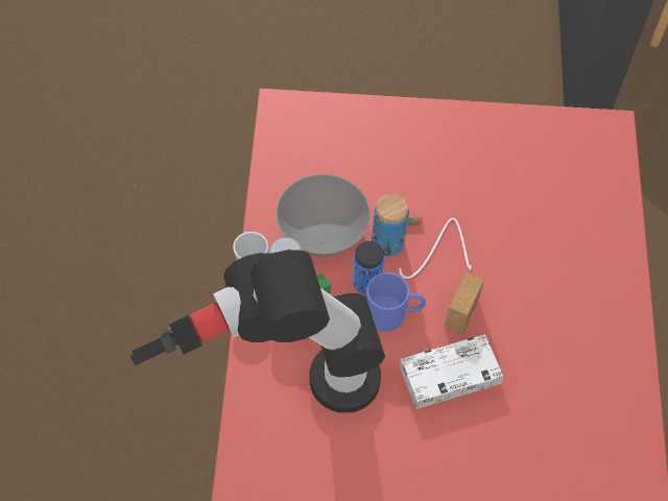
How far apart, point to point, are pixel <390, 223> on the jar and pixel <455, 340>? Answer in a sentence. Taking depth into account, pixel <390, 223> on the jar and pixel <455, 340> are 0.26 metres apart.
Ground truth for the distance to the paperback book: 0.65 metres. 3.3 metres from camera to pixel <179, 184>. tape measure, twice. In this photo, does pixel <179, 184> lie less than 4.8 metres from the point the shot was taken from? yes
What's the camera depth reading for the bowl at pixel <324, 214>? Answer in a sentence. The z-distance from the camera to the bowl at pixel <324, 214> is 2.37 metres.
